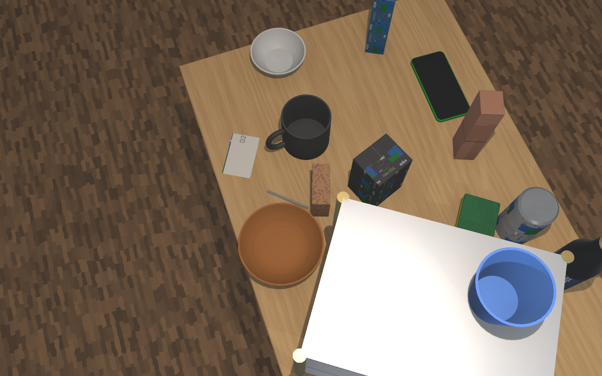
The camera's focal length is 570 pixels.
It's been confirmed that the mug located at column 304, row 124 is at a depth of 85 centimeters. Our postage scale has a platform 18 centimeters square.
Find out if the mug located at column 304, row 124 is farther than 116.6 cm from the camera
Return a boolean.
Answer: False
